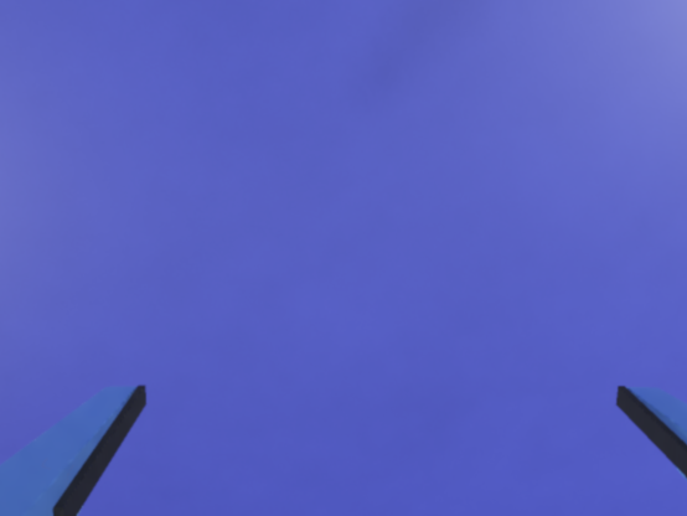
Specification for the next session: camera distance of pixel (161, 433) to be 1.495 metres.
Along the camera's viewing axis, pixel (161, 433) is 0.234 metres out.
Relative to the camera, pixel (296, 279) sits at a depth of 0.216 metres.
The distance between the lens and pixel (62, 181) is 0.186 metres.
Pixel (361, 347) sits 0.234 metres from the camera.
